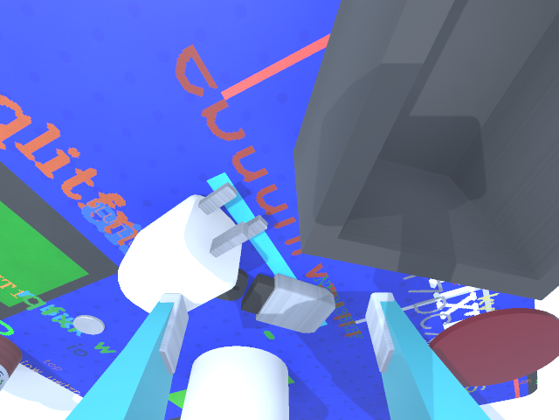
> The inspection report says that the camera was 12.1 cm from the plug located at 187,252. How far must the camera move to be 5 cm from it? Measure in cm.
Going by the figure you gave, it's 7.1 cm.
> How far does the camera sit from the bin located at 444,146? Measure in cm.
It's 13.6 cm away.
